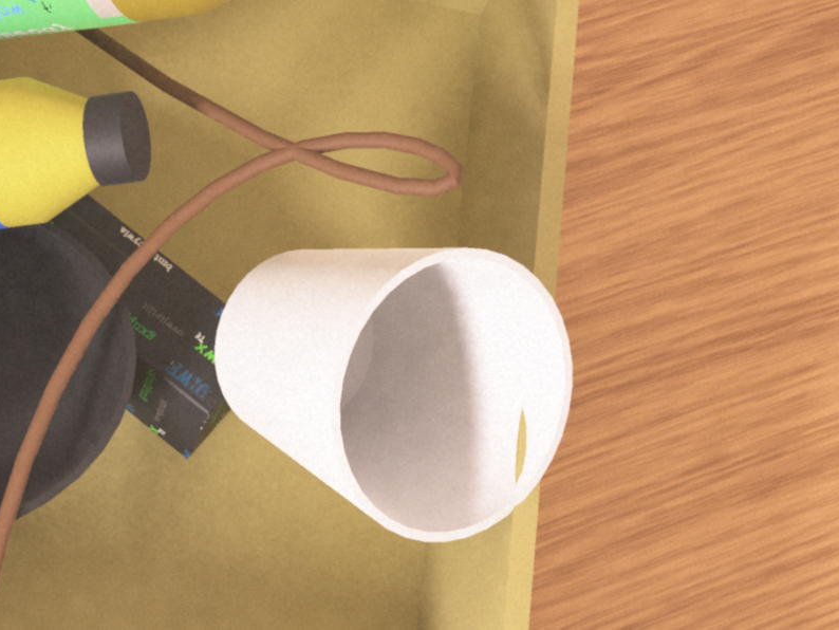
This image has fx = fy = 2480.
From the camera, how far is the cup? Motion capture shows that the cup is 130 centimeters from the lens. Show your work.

Depth = 130.0 cm (your figure)
There's nothing to calculate: the depth is 130.0 cm.
